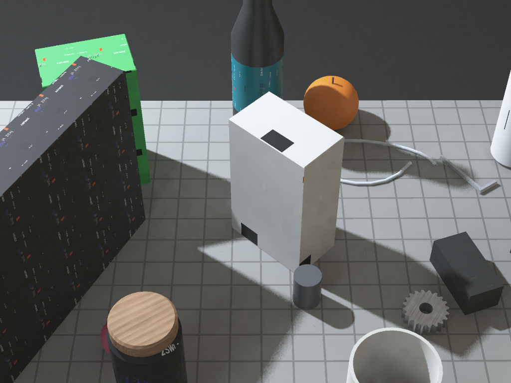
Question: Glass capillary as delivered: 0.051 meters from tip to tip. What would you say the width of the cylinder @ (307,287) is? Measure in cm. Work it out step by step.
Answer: Distance ≈ 89.3 cm
Edge pixels: (293, 286), (321, 288)
Size in pixels = √((321 − 293)² + (288 − 286)²) = 28 px
Focal length ≈ 900 px
True size = distance × size in pixels / focal length = 89.3 × 28 / 900 = 2.8 cm
